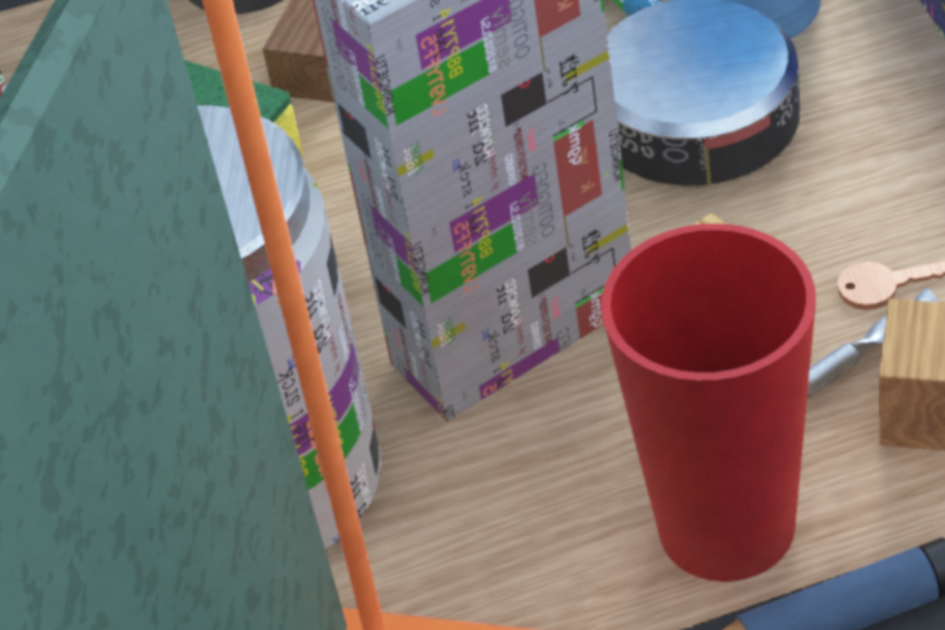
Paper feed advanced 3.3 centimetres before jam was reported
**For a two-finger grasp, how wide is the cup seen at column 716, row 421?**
The true width of the cup seen at column 716, row 421 is 5.9 centimetres.

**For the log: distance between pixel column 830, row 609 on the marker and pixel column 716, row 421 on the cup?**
The Euclidean distance from pixel column 830, row 609 on the marker to pixel column 716, row 421 on the cup measures 8.5 centimetres.

